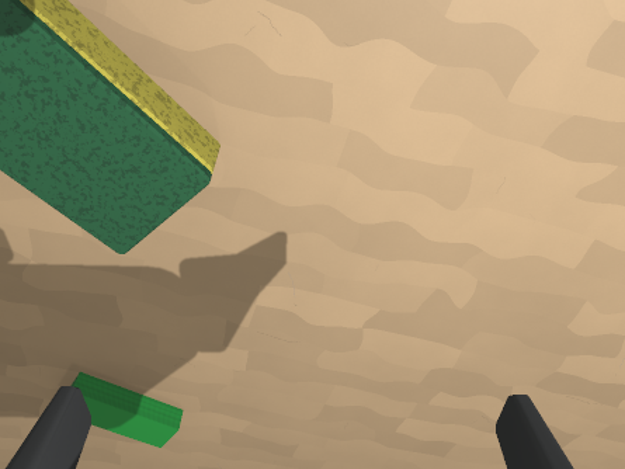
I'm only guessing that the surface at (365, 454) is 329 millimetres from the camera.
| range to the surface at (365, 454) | 362 millimetres. |
